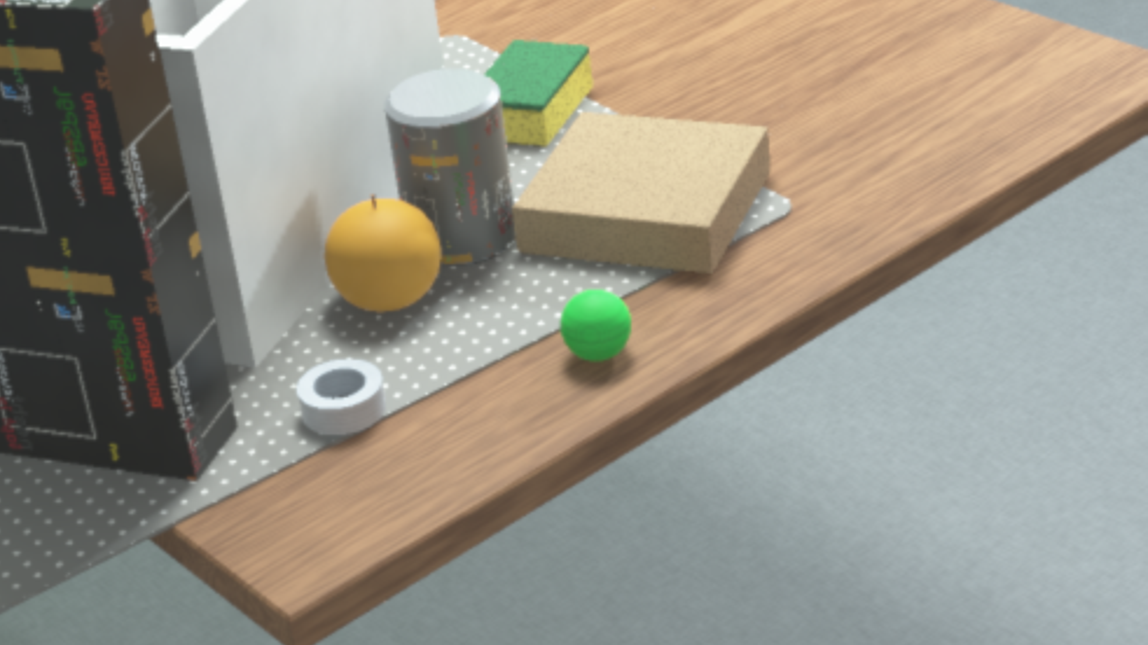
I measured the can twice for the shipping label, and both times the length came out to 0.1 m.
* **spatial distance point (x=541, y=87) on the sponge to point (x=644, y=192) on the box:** 0.14 m
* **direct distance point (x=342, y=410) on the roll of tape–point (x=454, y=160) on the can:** 0.16 m
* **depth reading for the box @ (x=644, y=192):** 1.2 m
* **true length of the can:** 0.1 m
